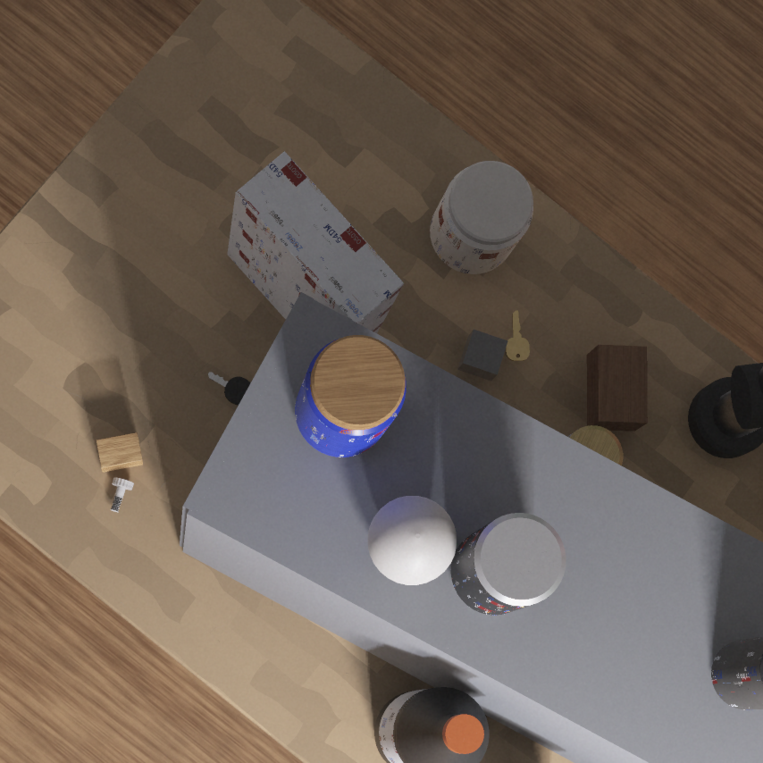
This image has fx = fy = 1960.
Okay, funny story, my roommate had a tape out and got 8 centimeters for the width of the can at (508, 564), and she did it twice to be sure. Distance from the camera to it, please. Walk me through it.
Real size = 8.0 cm (your figure)
Edge pixels: (487, 524), (528, 604)
Size in the image = √((528 − 487)² + (604 − 524)²) = 90 px
Depth = focal length × real size / size in the image = 1960 × 8.0 / 90 = 174.2 cm
